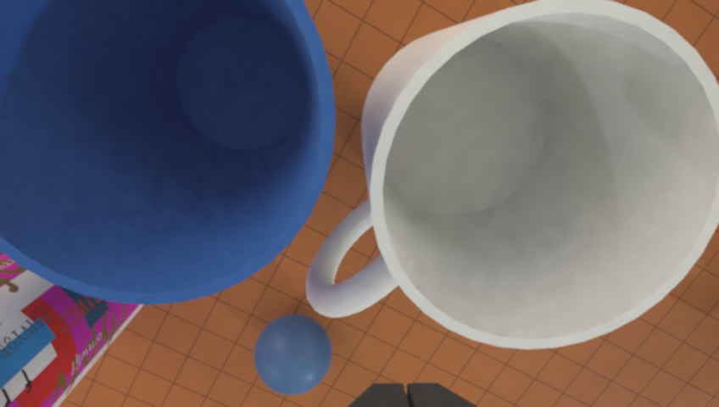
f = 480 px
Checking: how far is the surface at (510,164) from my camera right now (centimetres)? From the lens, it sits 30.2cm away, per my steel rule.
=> Depth: 30.2cm.
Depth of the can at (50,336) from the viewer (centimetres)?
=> 19.9cm.
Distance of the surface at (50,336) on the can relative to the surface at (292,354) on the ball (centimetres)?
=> It comes to 13.3cm.
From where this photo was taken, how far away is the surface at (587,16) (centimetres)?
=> 14.8cm.
